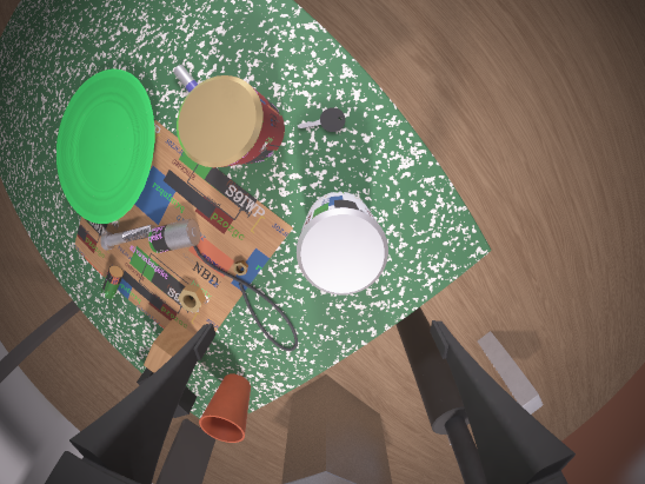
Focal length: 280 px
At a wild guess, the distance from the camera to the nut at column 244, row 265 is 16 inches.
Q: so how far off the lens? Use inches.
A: That's 13 inches.
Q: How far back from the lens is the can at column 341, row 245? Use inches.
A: 8.4 inches from the camera.
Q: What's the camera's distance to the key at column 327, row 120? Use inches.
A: Maybe 11.2 inches.
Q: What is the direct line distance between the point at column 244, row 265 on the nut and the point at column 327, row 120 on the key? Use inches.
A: Straight line: 7.7 inches.
